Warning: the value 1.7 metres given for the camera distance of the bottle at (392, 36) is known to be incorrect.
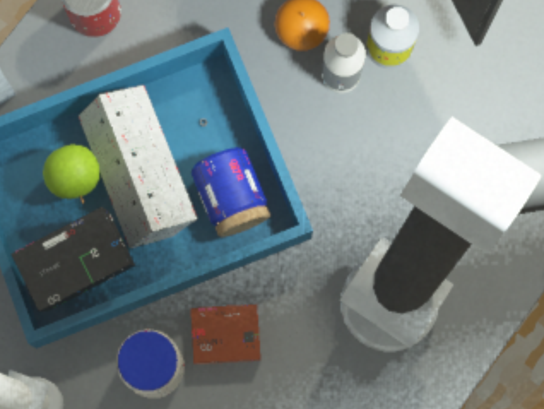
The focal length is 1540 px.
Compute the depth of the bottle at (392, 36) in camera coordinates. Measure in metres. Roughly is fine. approx. 2 metres
